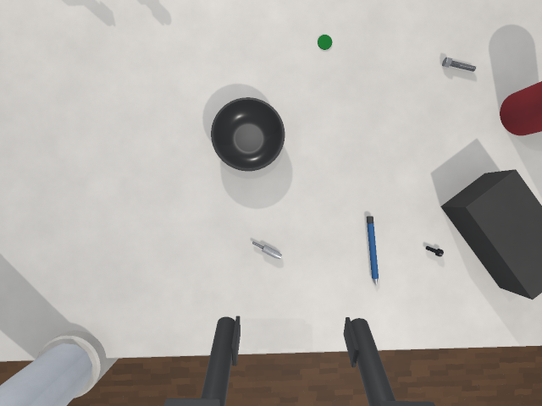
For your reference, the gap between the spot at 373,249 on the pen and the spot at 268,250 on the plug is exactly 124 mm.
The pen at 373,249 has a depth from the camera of 361 mm.
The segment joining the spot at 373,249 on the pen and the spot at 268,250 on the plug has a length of 124 mm.
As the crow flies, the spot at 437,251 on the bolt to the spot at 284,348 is 217 mm.
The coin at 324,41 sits 363 mm from the camera.
